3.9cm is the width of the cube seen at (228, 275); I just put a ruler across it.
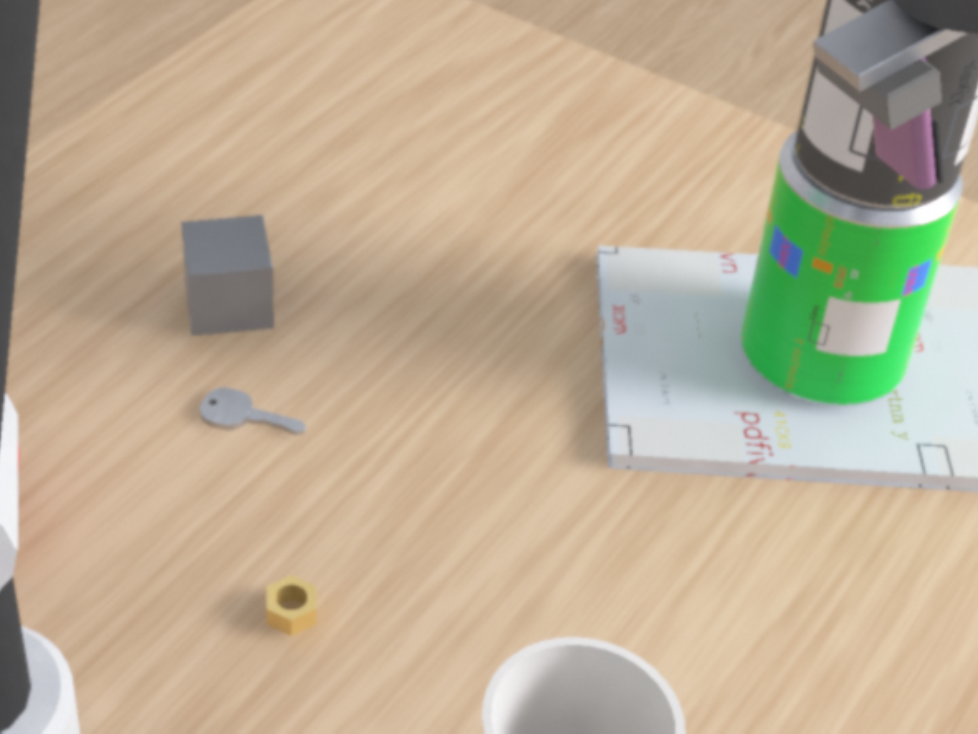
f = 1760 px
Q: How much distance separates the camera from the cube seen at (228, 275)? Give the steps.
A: Actual size ≈ 3.9 cm (as stated)
Edges: (186, 278), (271, 271)
Apparent size = sqrt((271 - 186)^2 + (278 - 271)^2) = 85 px
Depth = focal length * actual size / apparent size = 1760 * 3.9 / 85 = 80.8 cm
